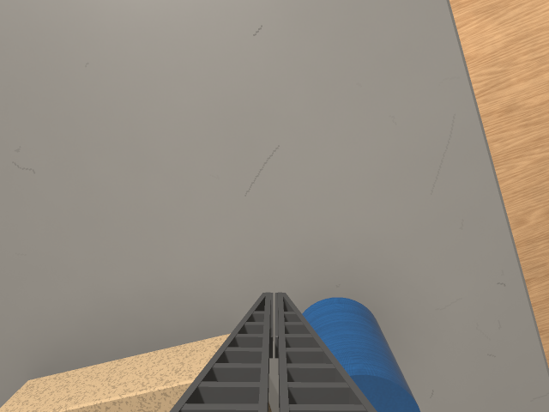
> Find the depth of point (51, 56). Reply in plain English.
0.17 meters, roughly.
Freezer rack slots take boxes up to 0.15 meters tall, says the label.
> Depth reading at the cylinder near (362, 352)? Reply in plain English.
I'd say 0.14 meters.
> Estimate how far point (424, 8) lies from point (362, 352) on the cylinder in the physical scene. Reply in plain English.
Straight line: 0.14 meters.
